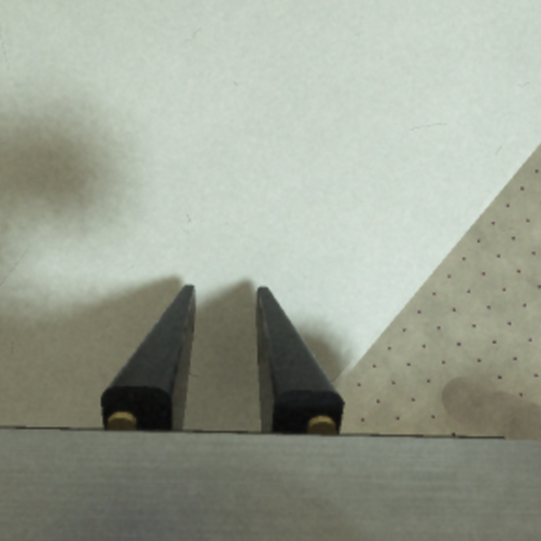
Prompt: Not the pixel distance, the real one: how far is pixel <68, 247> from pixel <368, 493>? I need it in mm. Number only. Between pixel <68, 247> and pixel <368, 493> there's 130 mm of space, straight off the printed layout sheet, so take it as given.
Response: 130

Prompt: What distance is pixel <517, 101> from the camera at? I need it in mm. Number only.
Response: 159

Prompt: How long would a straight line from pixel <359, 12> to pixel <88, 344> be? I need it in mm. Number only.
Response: 149

